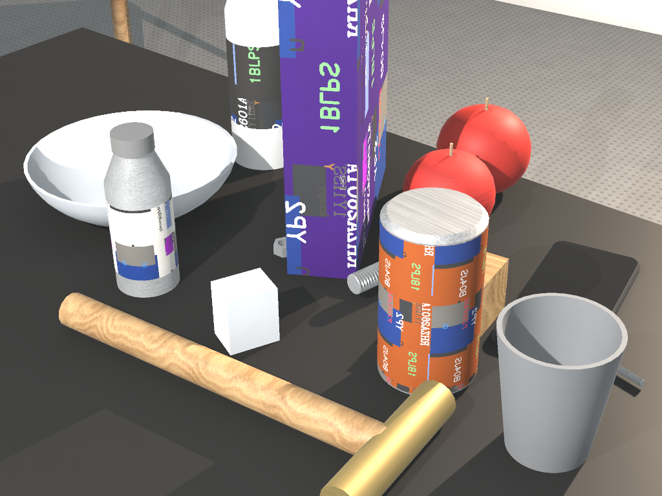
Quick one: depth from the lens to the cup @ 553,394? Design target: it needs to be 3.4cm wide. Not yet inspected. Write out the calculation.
Physical size ≈ 6.3 cm
Opposite edges: (500, 382), (613, 382)
Apparent size = 613 - 500 = 113 px
Focal length ≈ 1100 px
Distance = focal length · physical size / apparent size = 1100 · 6.3 / 113 = 61.3 cm
